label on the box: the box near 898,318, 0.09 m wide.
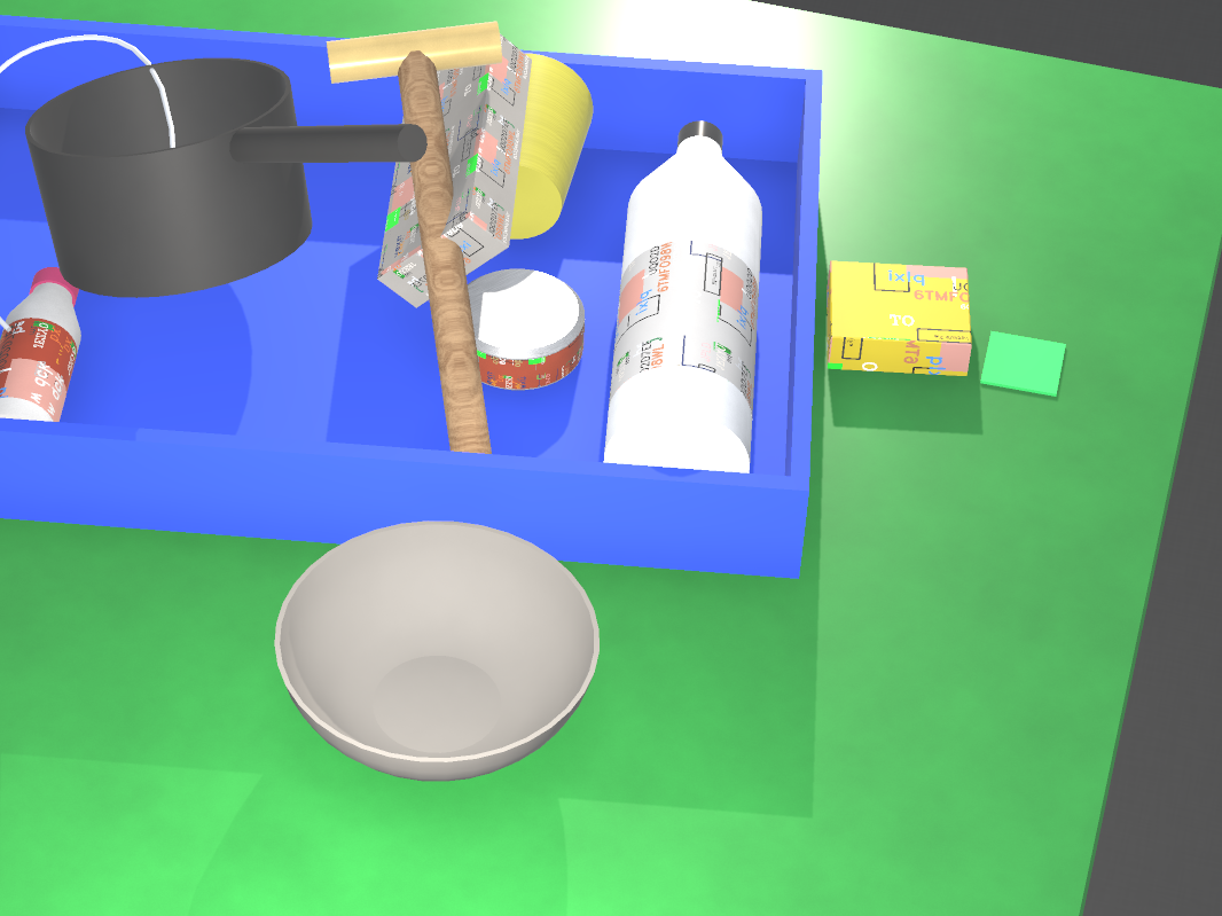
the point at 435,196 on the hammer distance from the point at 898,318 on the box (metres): 0.3
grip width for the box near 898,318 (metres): 0.09
